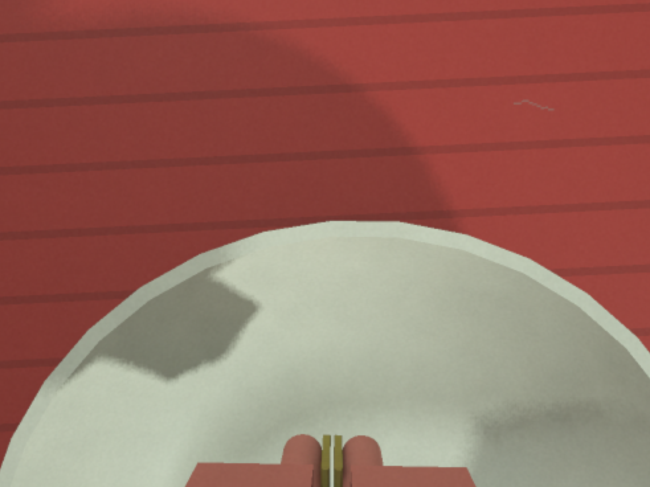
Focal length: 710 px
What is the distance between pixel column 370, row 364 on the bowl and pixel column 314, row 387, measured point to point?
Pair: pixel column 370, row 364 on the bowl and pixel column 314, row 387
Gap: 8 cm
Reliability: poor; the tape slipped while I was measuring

1.5 cm.

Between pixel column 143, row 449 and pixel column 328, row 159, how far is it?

8.1 cm.

